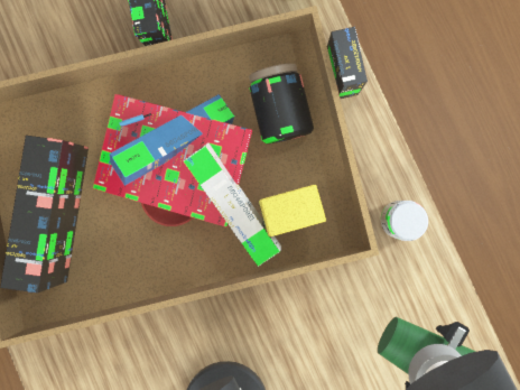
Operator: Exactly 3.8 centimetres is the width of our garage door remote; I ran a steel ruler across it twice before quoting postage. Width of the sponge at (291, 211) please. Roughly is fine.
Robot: 6 centimetres.
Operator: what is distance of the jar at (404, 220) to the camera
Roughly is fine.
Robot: 130 centimetres.
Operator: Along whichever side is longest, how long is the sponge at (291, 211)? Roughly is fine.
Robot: 9 centimetres.
